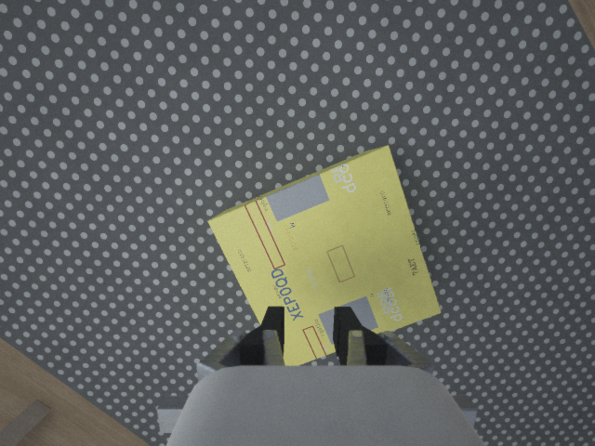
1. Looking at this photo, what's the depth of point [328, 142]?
~24 cm
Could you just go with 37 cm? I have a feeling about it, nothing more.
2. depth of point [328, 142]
~24 cm
